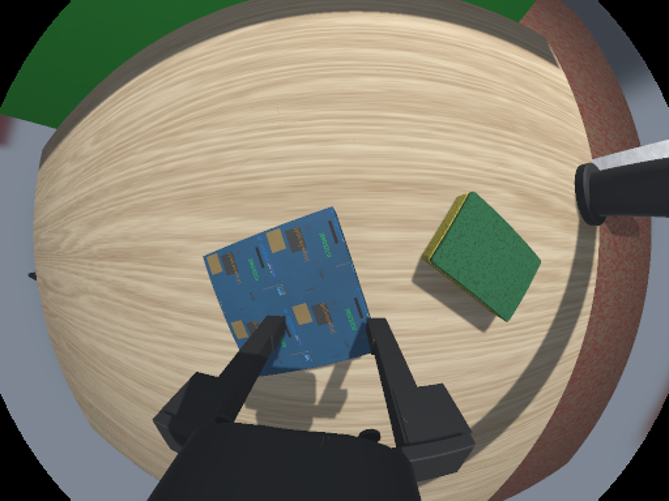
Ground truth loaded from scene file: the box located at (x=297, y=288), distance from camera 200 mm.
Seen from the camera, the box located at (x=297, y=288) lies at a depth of 200 mm.
